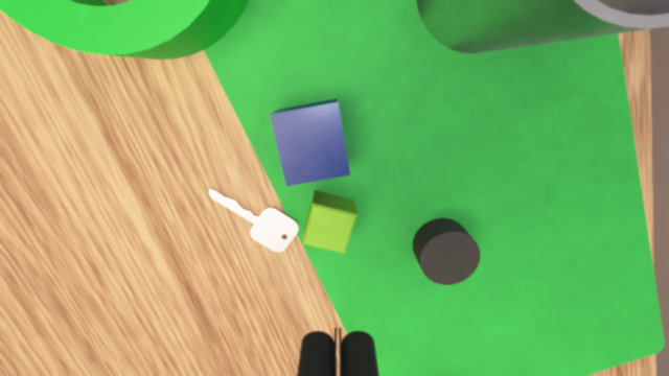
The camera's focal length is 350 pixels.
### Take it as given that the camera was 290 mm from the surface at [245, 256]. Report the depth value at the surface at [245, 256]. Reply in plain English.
No need to estimate: it's 290 mm.

